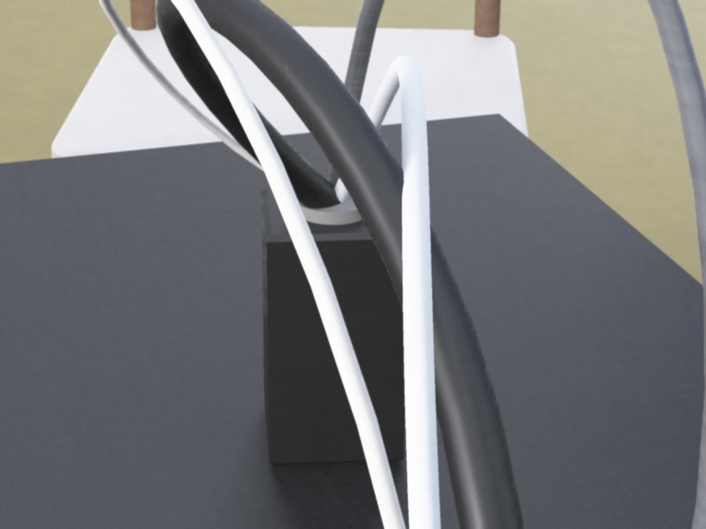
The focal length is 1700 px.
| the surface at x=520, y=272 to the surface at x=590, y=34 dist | 2696mm |
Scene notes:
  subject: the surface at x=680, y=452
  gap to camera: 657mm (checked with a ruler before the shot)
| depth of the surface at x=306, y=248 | 276mm |
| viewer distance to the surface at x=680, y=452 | 657mm |
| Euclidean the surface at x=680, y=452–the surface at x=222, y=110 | 232mm |
